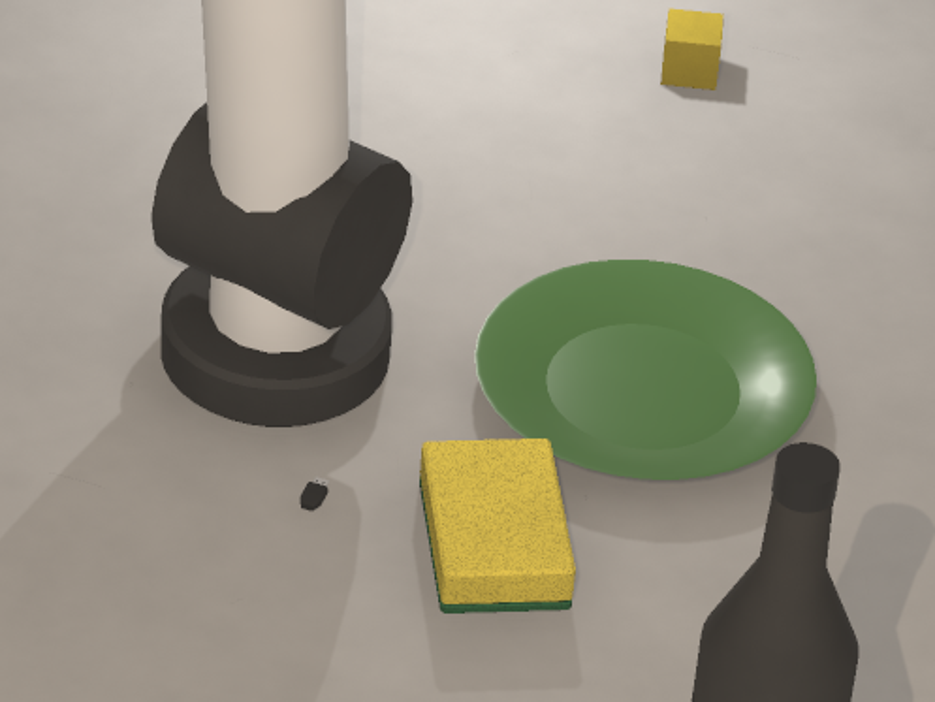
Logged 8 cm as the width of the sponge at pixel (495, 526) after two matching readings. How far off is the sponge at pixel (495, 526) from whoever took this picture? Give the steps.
Physical size: about 8.0 cm (your figure)
Edge pixels: (427, 527), (564, 523)
Size in the image = sqrt((564 - 427)^2 + (527 - 523)^2) = 137 px
Focal length: about 4550 px
Distance = focal length * physical size / size in the image = 4550 * 8.0 / 137 = 265.7 cm
